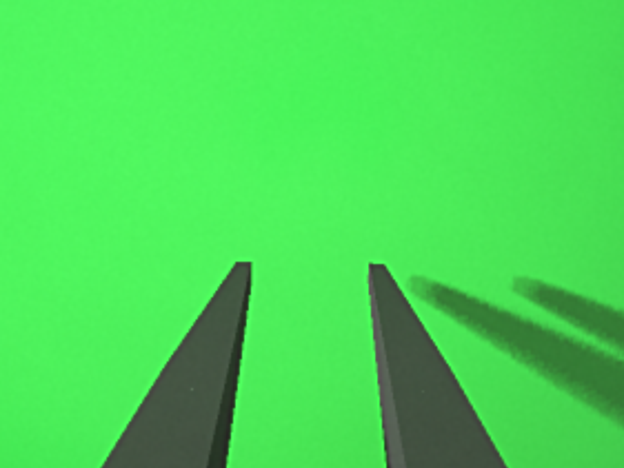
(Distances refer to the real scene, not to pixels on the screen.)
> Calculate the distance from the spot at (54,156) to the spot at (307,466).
About 152 millimeters, straight-line.
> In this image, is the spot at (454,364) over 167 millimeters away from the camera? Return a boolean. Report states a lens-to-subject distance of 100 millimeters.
false
